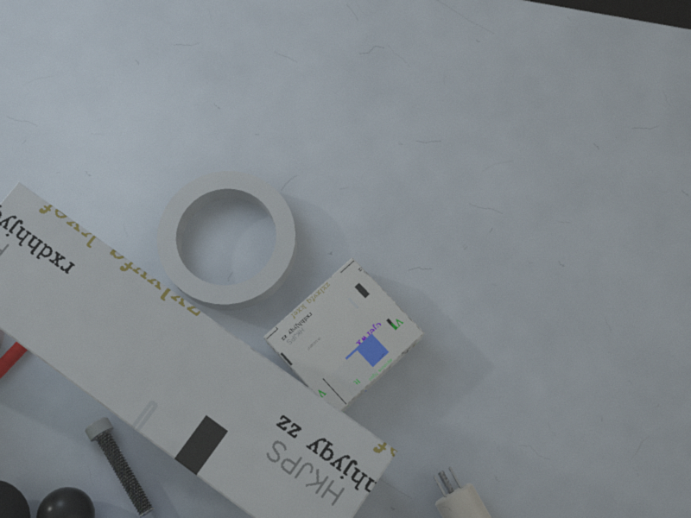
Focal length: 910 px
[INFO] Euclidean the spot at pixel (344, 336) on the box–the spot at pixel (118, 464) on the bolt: 18.7 cm
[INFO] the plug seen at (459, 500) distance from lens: 63.1 cm
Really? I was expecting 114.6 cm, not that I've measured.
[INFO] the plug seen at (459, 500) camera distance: 63.1 cm
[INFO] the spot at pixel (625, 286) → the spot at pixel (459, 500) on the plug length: 21.2 cm
